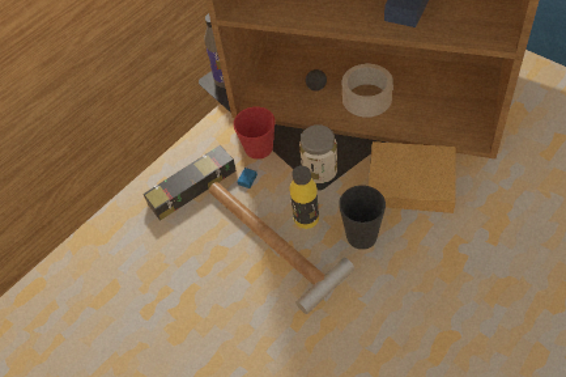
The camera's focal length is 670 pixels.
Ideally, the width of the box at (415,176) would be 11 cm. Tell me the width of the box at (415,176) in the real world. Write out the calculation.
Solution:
Distance from the camera ~ 115.7 cm
Edges: (370, 174), (455, 180)
Apparent size = sqrt((455 - 370)**2 + (180 - 174)**2) = 85 px
True size = distance from the camera * apparent size / focal length = 115.7 * 85 / 670 = 14.7 cm
